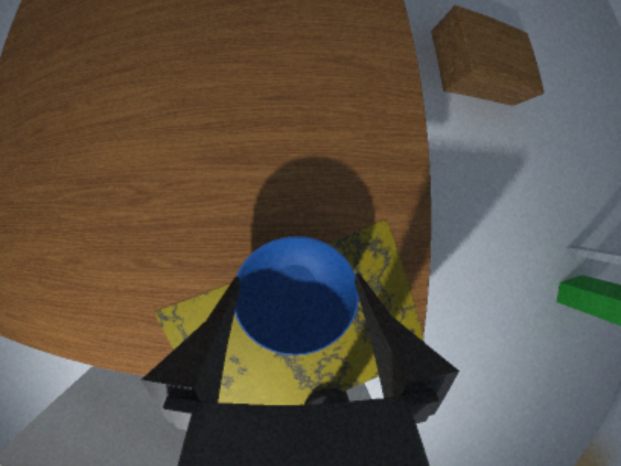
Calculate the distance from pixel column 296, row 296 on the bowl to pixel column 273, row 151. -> 0.235 metres
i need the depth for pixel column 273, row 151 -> 0.428 metres
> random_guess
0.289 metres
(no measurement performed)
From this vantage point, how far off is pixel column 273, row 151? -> 0.428 metres
